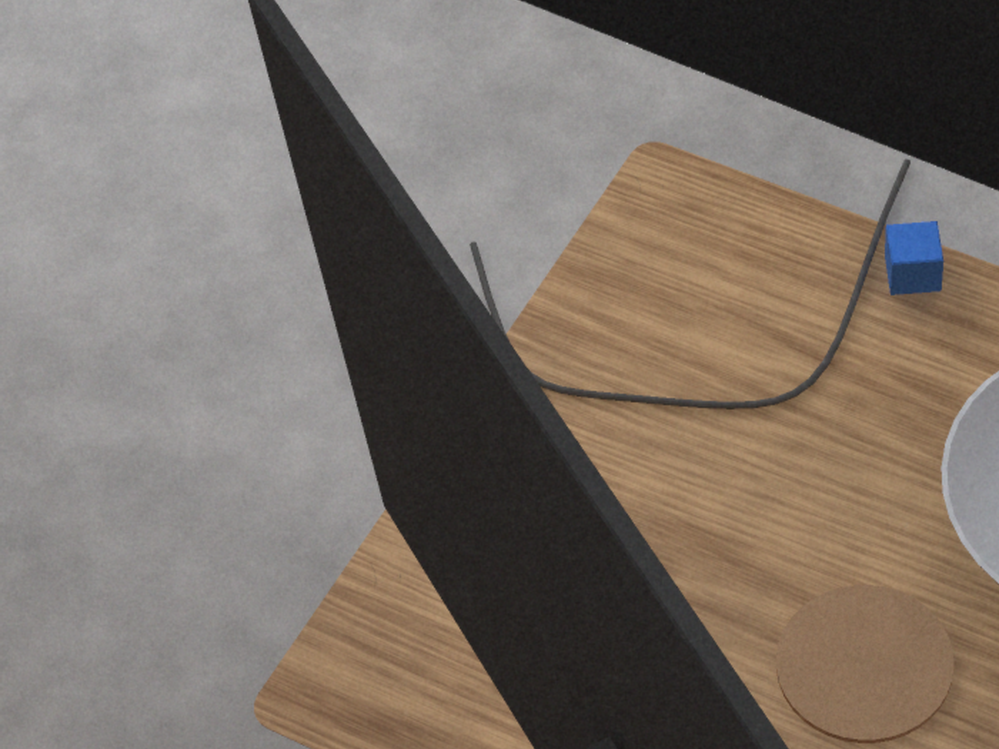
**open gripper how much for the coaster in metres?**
Approx. 0.09 m

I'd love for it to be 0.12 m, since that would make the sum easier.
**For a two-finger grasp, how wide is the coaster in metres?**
Approx. 0.09 m

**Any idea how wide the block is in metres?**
Approx. 0.03 m

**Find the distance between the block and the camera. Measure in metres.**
Approx. 1.38 m

